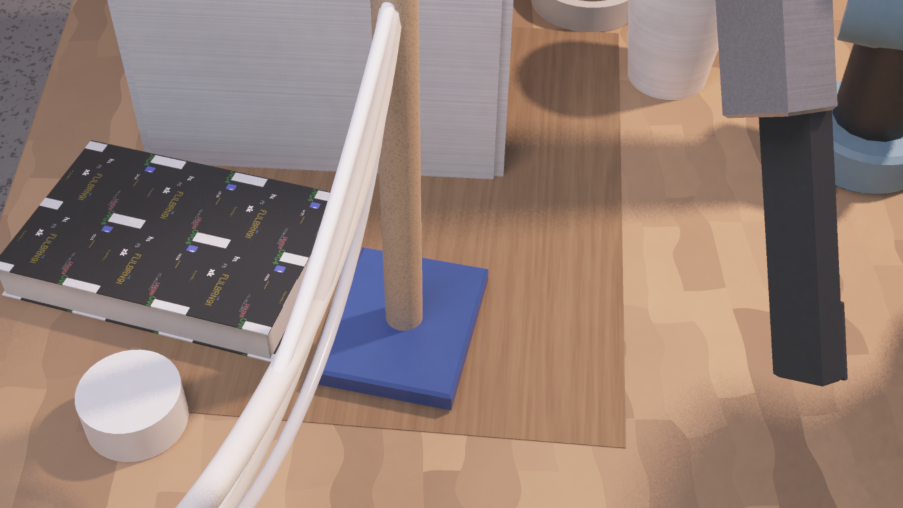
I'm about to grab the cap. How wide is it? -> 5.7 cm
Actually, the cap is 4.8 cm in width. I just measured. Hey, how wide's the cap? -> 4.8 cm
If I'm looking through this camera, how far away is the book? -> 60.6 cm
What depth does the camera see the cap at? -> 53.4 cm
